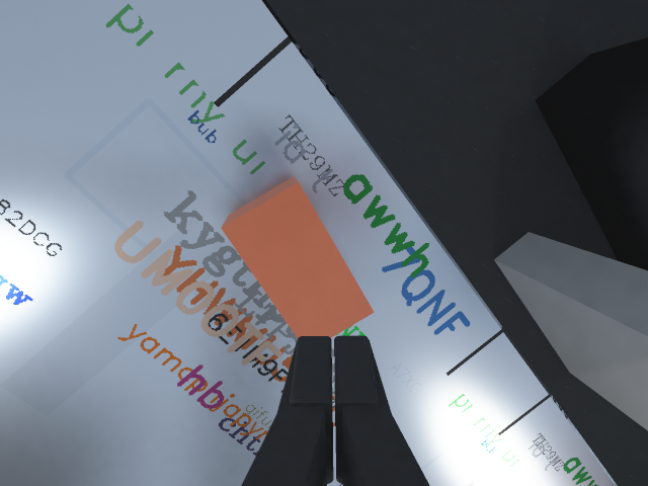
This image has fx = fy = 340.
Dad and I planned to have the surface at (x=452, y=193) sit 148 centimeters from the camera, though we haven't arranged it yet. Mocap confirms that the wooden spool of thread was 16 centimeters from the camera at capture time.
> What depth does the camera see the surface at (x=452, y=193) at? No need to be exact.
about 112 centimeters
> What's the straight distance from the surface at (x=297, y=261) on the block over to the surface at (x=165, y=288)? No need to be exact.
about 8 centimeters
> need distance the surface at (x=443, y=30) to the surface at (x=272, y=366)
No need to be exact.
about 111 centimeters
